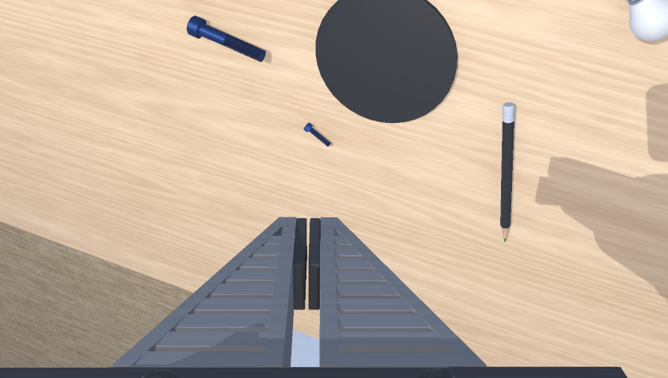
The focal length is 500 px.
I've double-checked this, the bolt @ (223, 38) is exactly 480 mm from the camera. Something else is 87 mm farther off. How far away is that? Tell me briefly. That would be 567 mm.
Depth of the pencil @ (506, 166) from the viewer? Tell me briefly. The camera is separated from the pencil @ (506, 166) by 471 mm.
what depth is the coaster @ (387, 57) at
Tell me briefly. The z-distance from the camera to the coaster @ (387, 57) is 446 mm.
